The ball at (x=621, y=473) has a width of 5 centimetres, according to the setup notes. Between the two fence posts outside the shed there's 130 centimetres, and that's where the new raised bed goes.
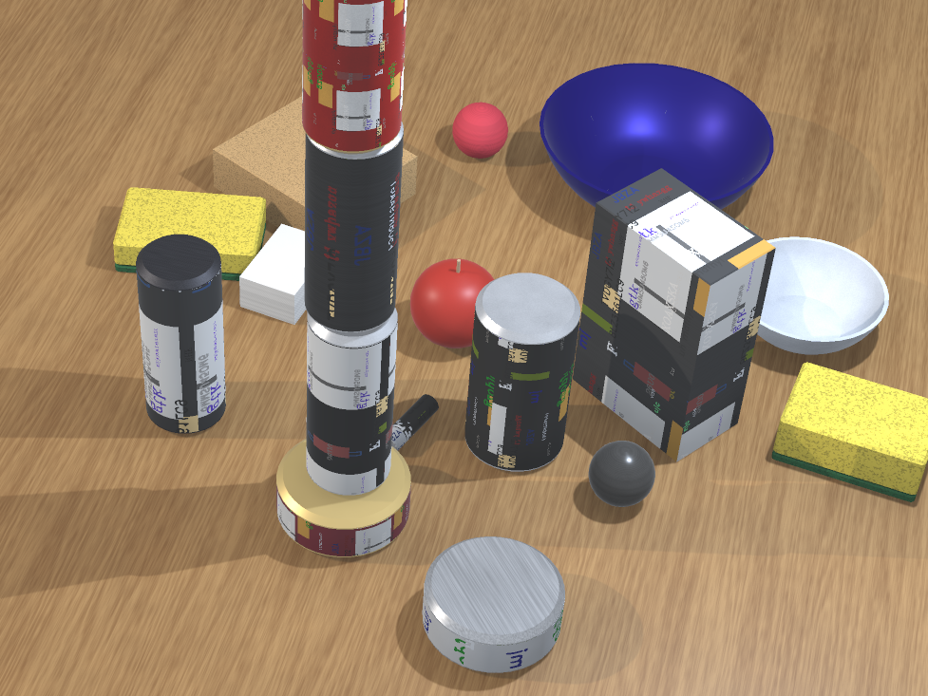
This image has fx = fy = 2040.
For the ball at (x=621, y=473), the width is 5 centimetres.
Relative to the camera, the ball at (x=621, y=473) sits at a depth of 155 centimetres.
